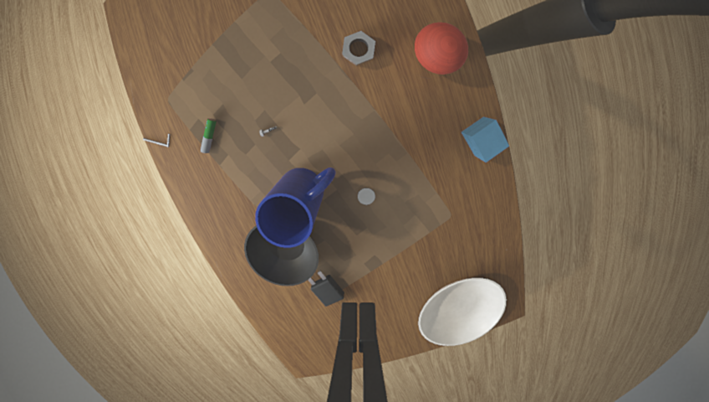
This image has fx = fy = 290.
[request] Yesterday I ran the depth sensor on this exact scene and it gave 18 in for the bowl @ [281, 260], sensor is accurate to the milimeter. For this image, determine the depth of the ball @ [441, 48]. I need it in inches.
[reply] about 11.2 in
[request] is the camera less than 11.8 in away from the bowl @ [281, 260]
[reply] nope
